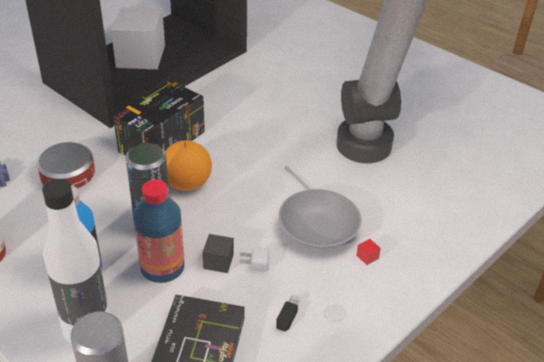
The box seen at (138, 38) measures 0.09 m across.
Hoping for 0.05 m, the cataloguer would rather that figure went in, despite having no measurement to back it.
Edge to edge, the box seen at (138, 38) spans 0.09 m.
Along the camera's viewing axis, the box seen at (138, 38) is 1.27 m out.
